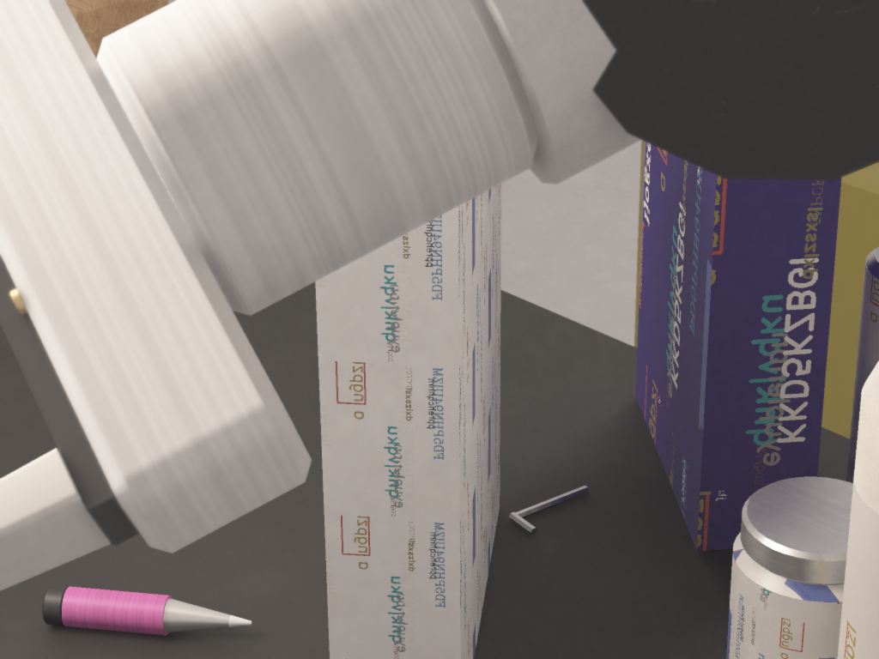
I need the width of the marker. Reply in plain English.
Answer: The width across the marker works out to 0.7 inches.
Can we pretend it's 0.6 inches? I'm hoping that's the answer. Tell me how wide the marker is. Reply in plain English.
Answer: The true width of the marker is 0.7 inches.
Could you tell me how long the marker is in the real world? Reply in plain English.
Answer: The span of the marker along its longest direction is 3.8 inches.
